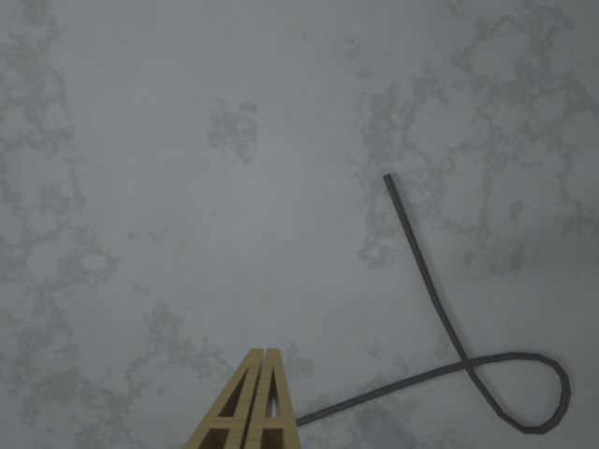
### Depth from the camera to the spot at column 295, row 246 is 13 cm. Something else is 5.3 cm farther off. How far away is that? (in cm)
18.3 cm

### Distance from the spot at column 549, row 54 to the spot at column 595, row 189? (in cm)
~6.3 cm

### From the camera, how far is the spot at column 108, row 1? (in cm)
~11.3 cm

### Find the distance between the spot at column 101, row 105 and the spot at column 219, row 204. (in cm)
~6.1 cm

